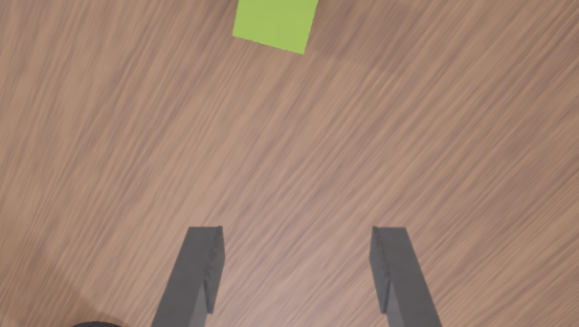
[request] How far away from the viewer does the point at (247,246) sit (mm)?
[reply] 363
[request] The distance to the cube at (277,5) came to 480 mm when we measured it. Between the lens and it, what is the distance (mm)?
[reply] 480
